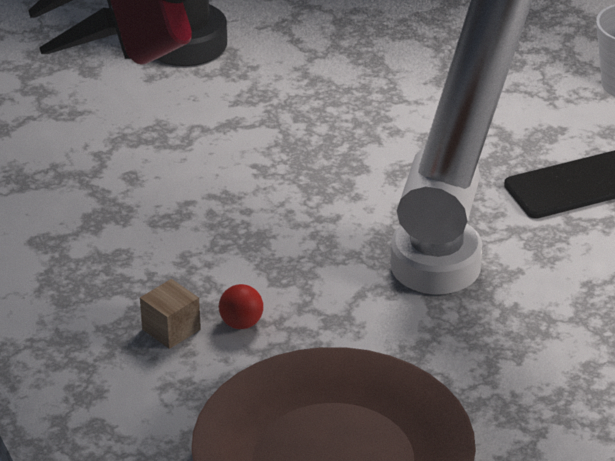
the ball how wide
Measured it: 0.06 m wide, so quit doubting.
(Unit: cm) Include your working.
True size ≈ 6.0 cm, as given
There's nothing to calculate: the width is 6.0 cm.
